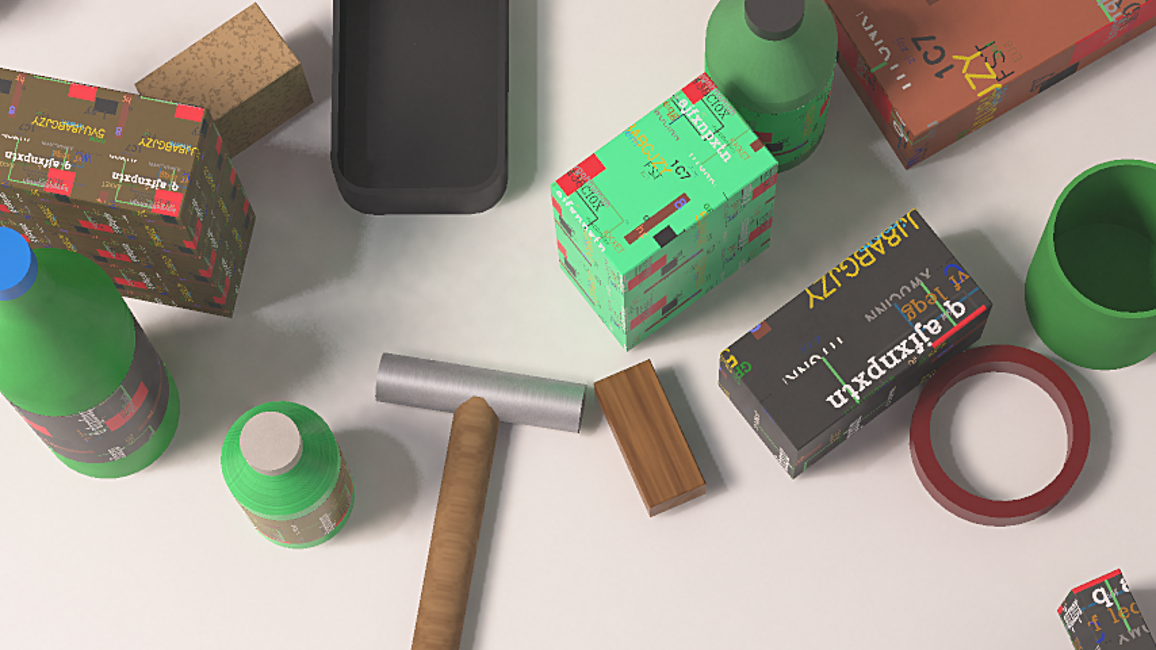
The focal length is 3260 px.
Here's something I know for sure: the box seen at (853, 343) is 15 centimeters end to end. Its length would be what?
The true length of the box seen at (853, 343), not its pixel size, is 15 centimeters.
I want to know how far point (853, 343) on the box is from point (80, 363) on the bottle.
The straight-line distance between point (853, 343) on the box and point (80, 363) on the bottle is 44 centimeters.
